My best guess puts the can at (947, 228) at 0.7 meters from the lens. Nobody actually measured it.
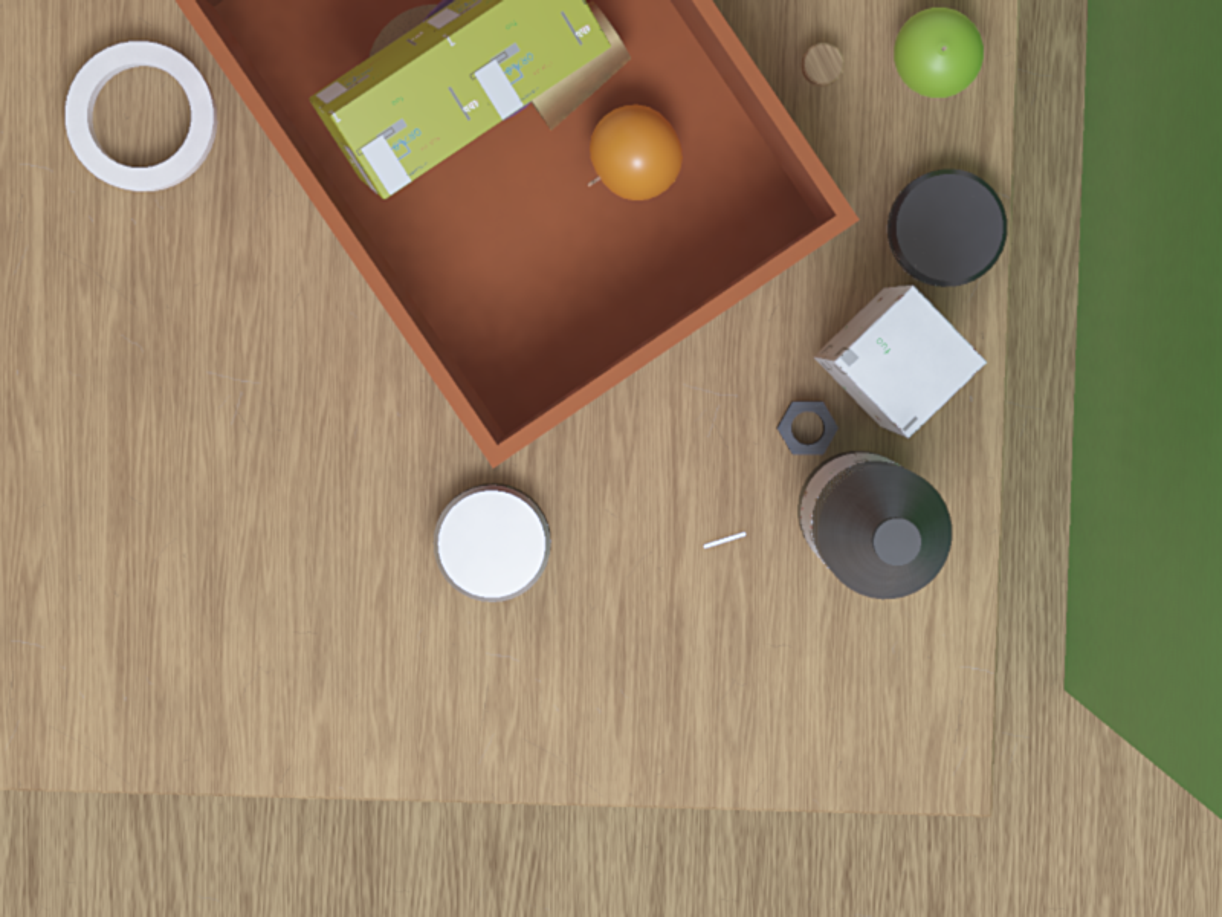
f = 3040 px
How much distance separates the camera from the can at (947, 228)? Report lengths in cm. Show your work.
True span ≈ 8.6 cm
Edges: (888, 227), (1007, 227)
Span in the image = 1007 − 888 = 119 px
Distance from the camera = focal length × true span / span in the image = 3040 × 8.6 / 119 = 219.7 cm
